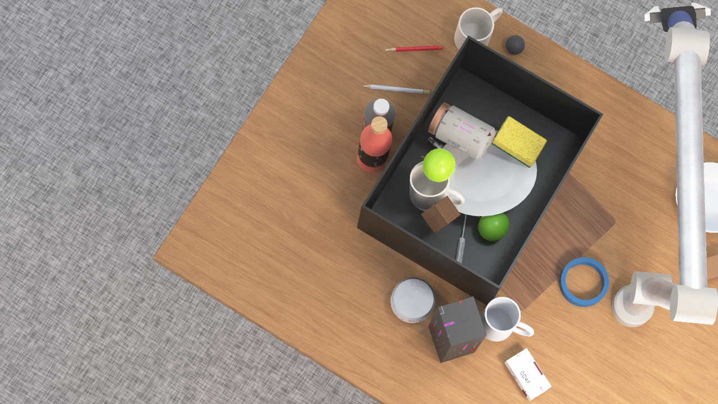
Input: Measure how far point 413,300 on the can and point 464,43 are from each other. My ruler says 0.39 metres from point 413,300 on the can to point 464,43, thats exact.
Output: Between point 413,300 on the can and point 464,43, the distance is 0.39 metres.
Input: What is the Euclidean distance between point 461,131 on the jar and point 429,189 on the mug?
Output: In the real scene, point 461,131 on the jar and point 429,189 on the mug are separated by 0.1 metres, point to point.
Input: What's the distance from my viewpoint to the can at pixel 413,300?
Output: The distance between the lens and the can at pixel 413,300 is 2.62 metres.
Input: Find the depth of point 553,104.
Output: Along the camera's viewing axis, point 553,104 is 2.67 metres out.
